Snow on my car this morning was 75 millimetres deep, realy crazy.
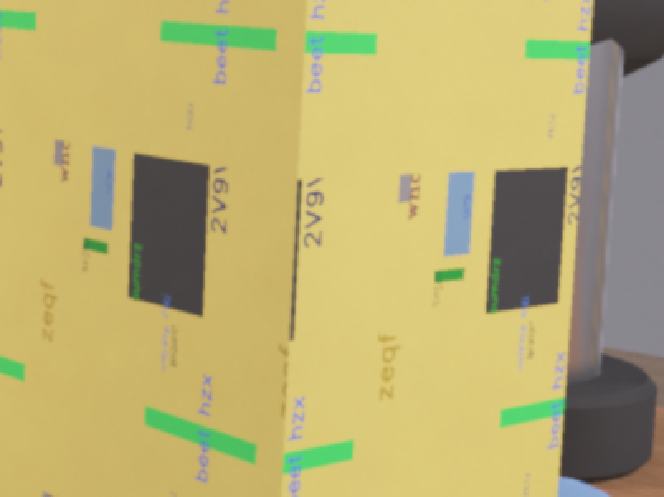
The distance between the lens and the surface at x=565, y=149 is 233 millimetres.
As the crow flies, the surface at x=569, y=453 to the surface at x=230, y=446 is 432 millimetres.
